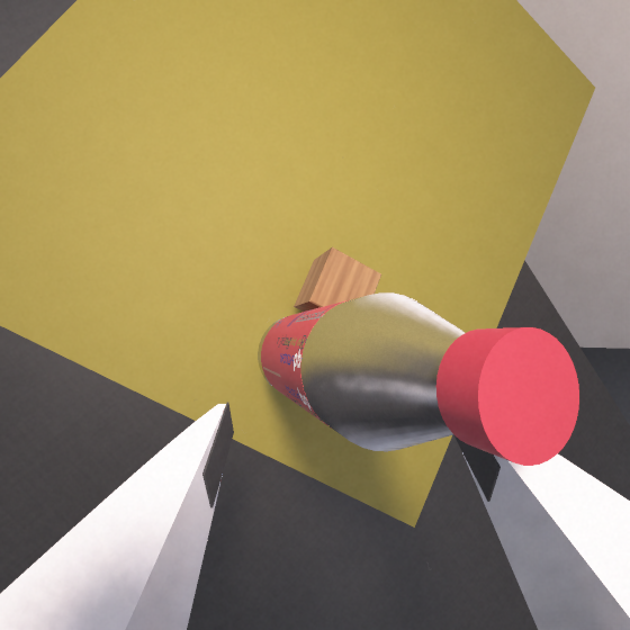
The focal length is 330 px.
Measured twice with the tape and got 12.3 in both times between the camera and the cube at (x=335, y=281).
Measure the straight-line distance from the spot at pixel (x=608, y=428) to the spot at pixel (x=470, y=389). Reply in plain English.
23.2 in
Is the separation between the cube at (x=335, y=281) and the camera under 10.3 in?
nope
